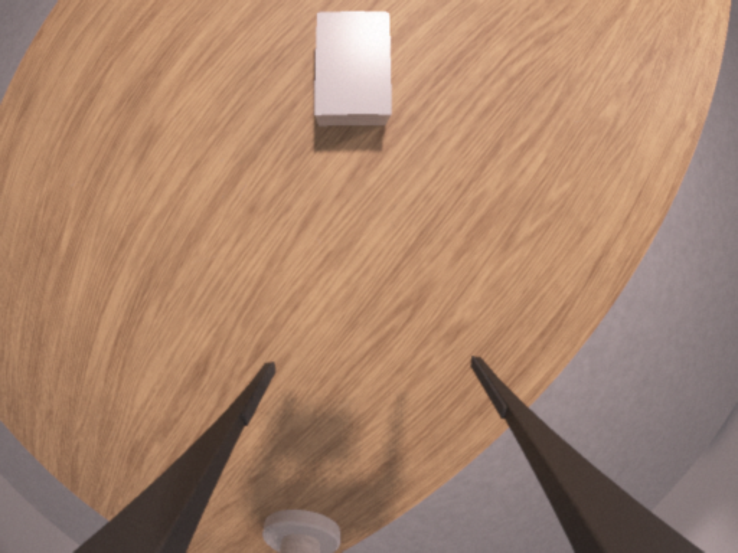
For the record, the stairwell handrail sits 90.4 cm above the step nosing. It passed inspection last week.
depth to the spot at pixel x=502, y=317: 24.7 cm
